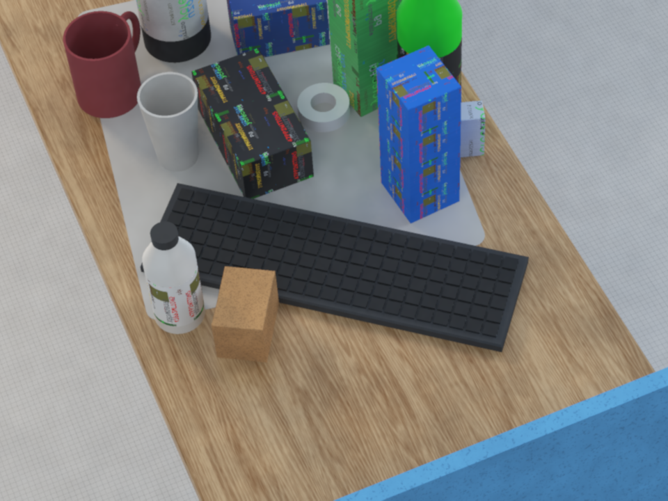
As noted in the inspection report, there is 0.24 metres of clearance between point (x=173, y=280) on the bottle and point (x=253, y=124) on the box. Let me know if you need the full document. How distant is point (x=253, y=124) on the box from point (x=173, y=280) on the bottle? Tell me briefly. Based on your figure, 0.24 metres.
